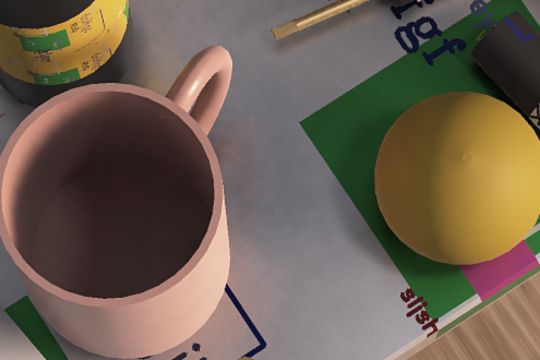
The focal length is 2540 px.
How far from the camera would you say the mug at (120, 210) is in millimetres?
It's roughly 1001 mm from the lens.
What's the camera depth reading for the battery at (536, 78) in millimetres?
It's roughly 990 mm from the lens.
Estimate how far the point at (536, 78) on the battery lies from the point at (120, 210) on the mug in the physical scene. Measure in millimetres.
About 171 mm apart.
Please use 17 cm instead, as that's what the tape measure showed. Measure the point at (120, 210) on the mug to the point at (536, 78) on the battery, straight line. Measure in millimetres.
You said it's 170 mm.
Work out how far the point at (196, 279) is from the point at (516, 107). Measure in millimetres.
176 mm
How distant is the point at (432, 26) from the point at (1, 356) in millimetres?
I get 215 mm.
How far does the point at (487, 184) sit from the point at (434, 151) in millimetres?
It comes to 23 mm.
